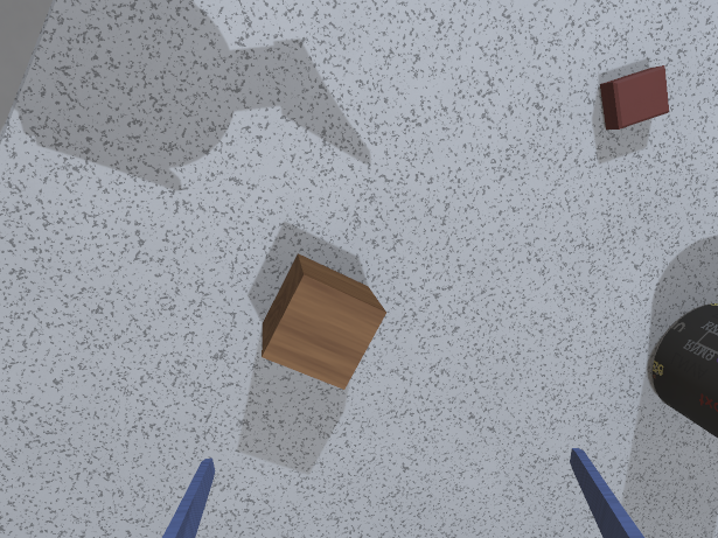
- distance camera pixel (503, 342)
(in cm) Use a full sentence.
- Relative to the camera, pixel (503, 342) sits at a depth of 28.4 cm.
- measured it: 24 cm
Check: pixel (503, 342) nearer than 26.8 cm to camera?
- Yes
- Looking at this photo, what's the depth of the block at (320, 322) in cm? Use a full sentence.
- The distance between the lens and the block at (320, 322) is 18.2 cm.
